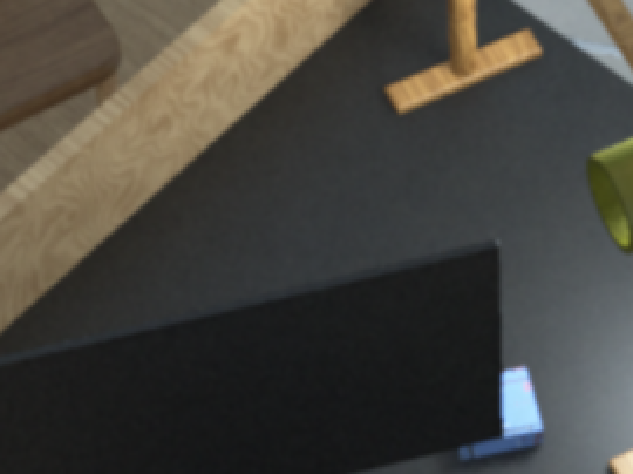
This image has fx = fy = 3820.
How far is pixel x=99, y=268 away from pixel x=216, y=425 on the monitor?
The vector from pixel x=216, y=425 on the monitor to pixel x=99, y=268 has a length of 46cm.
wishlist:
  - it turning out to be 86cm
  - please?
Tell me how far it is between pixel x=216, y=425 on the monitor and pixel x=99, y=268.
From pixel x=216, y=425 on the monitor to pixel x=99, y=268 it is 46cm.
